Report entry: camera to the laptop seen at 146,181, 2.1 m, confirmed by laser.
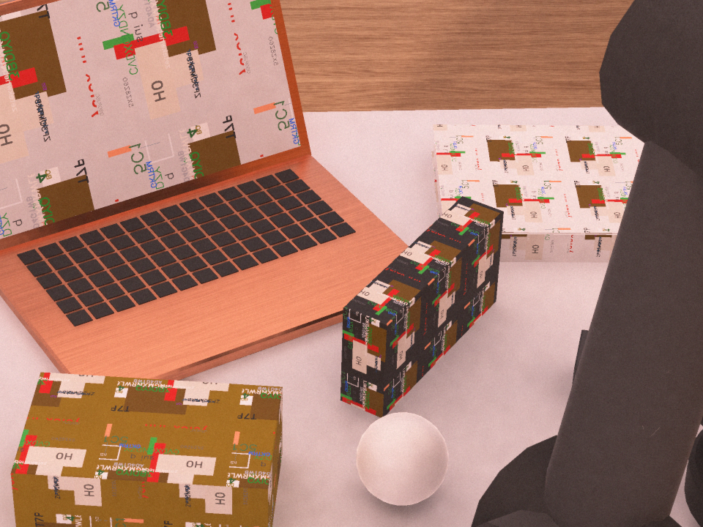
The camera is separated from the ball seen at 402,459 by 1.7 m.
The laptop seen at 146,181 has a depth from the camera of 2.1 m.
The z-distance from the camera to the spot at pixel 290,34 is 4.4 m.
